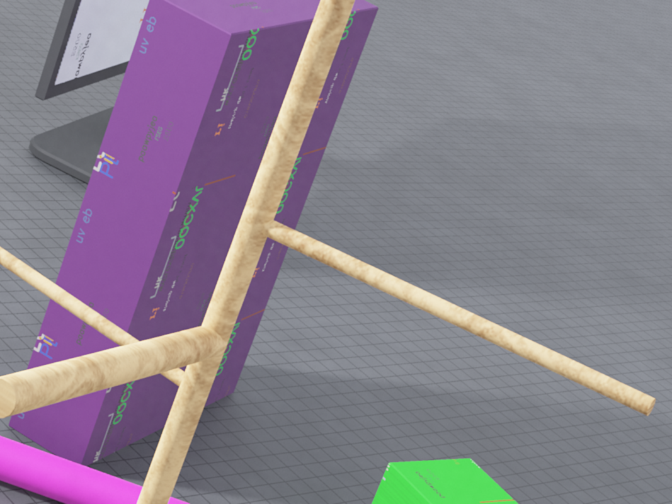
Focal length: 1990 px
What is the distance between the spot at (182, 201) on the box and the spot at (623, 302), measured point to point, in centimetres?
76.6
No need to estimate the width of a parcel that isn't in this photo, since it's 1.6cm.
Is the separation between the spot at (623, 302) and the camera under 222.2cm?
Yes.
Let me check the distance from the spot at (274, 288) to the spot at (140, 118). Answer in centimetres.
44.8
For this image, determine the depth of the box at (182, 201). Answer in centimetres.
118.3
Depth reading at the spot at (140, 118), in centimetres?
117.1
